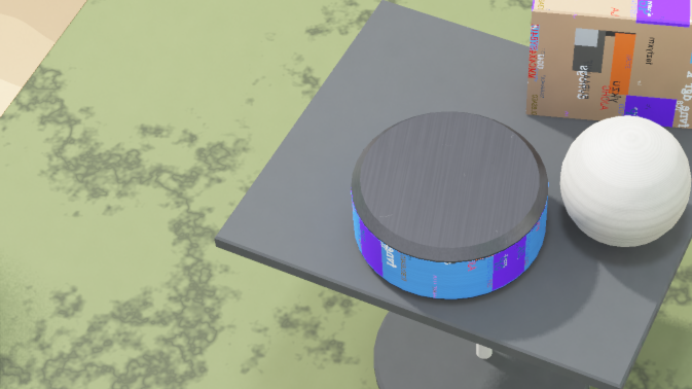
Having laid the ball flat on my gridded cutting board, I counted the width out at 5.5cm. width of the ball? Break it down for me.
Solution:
Real span = 5.5 cm (from the question)
There's nothing to calculate: the width is 5.5 cm.
